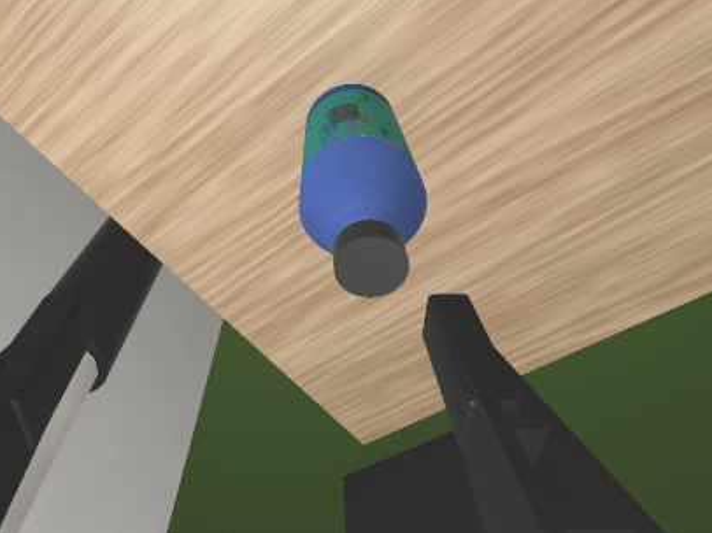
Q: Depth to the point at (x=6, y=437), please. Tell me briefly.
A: About 83 millimetres from the camera.
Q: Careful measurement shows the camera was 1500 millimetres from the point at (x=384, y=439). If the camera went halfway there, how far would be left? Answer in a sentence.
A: That would be 750 millimetres.
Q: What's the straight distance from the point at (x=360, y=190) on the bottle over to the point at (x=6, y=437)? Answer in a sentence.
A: It comes to 145 millimetres.
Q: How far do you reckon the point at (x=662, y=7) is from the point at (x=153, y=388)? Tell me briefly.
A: 693 millimetres
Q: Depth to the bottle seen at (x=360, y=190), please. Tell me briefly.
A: Depth: 195 millimetres.
